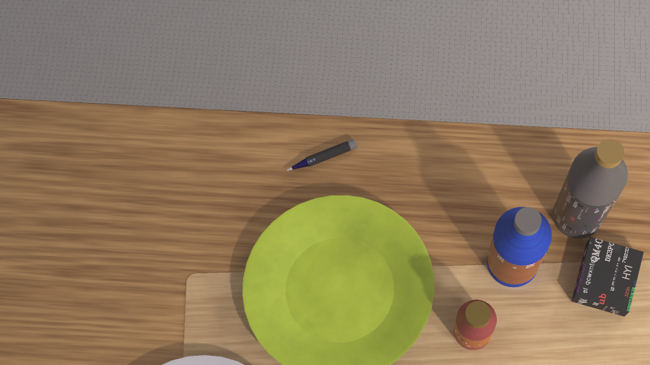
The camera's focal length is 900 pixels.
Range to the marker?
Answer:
47.8in
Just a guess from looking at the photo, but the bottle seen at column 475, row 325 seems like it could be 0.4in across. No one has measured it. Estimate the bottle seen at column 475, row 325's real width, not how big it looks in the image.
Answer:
1.8in
